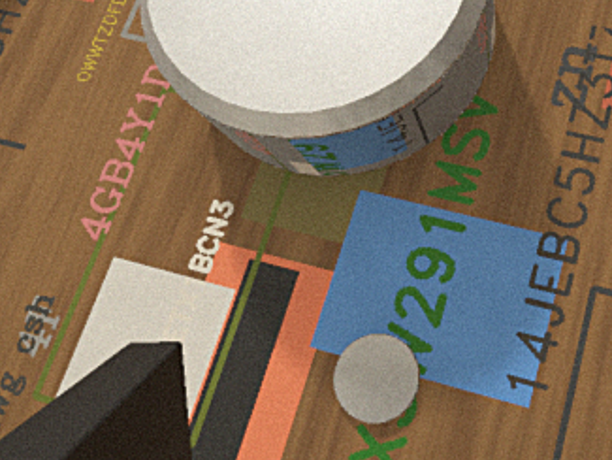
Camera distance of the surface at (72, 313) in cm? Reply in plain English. Relative to the camera, the surface at (72, 313) sits at a depth of 19.2 centimeters.
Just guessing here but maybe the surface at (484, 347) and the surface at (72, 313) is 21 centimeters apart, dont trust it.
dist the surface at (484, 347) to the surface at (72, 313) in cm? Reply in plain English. Measured in 3D, the distance from the surface at (484, 347) to the surface at (72, 313) is 10.7 centimeters.
